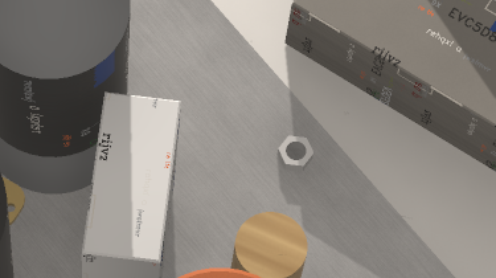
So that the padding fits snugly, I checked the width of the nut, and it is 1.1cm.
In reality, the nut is 1.1cm wide.
